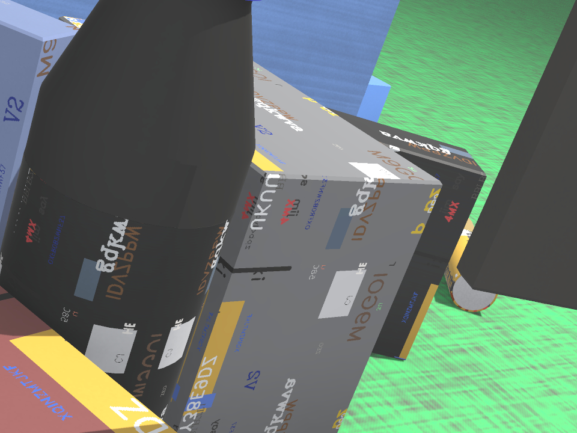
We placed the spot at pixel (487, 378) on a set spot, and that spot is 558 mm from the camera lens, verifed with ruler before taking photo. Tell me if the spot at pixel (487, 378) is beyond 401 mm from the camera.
yes
